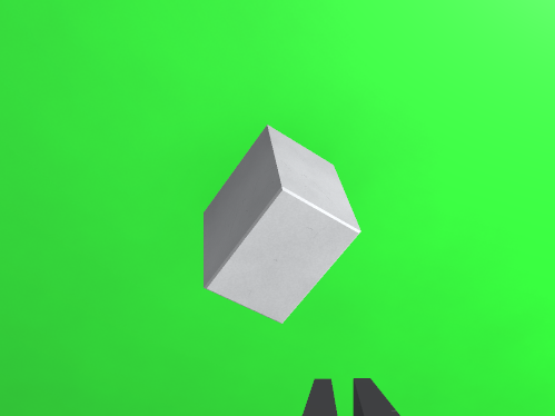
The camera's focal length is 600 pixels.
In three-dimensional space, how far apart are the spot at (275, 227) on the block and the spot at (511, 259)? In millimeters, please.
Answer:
168 millimeters
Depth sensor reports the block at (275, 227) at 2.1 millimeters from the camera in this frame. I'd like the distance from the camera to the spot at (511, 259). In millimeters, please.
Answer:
334 millimeters
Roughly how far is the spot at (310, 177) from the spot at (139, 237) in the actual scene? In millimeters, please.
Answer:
99 millimeters
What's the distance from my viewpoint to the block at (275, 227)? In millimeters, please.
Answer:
It looks closer to 233 millimeters, so I'd double-check that 2.1 millimeters.
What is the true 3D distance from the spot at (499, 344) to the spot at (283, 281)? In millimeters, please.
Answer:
189 millimeters
